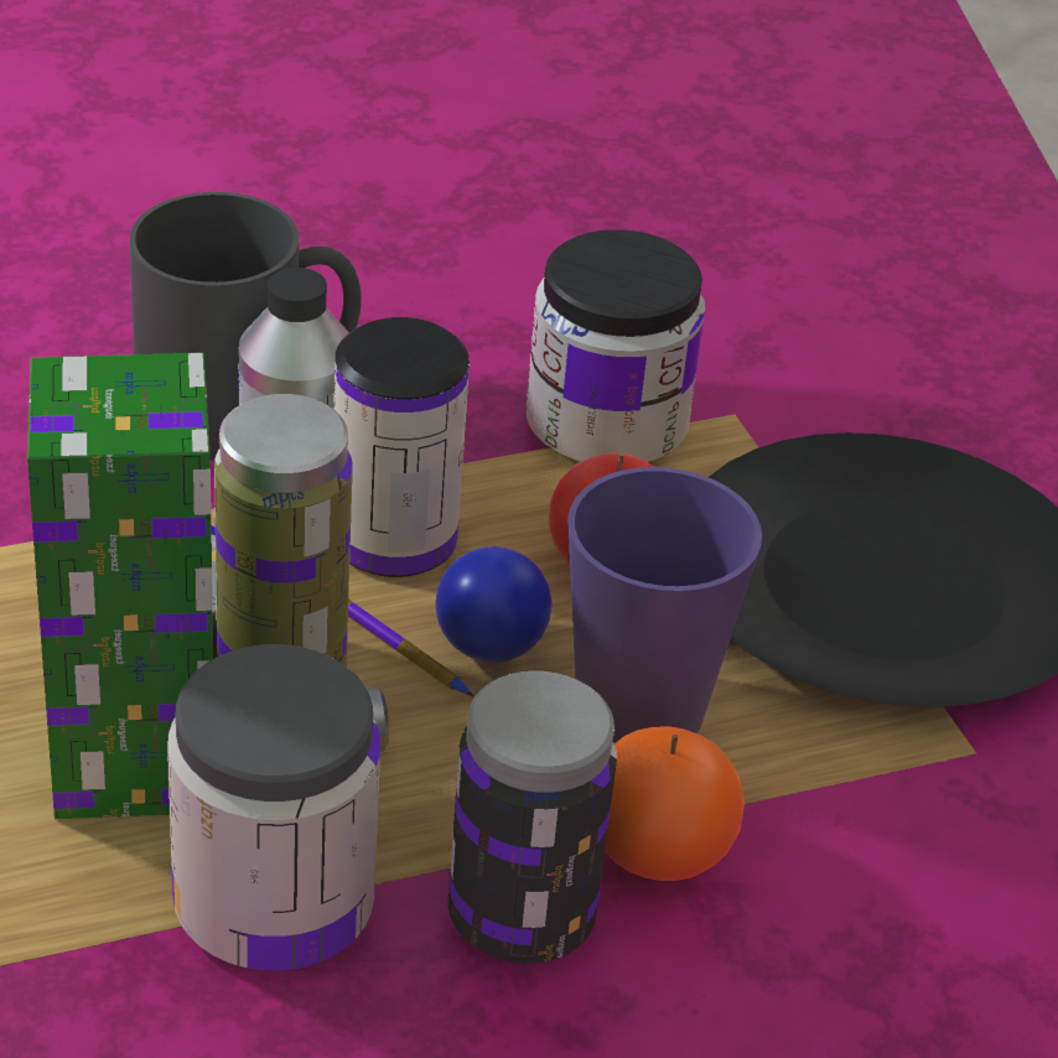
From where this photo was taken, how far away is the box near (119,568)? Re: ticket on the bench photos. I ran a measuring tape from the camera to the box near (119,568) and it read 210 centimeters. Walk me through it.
Depth ≈ 210.0 cm, as given
There's nothing to calculate: the depth is 210.0 cm.
